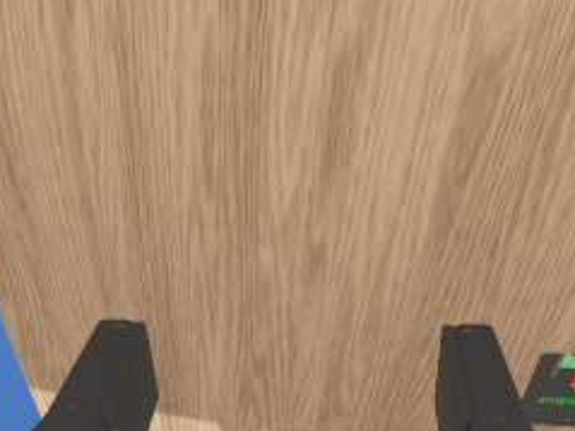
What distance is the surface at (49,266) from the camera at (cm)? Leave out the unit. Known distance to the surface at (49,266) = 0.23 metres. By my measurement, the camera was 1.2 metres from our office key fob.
23
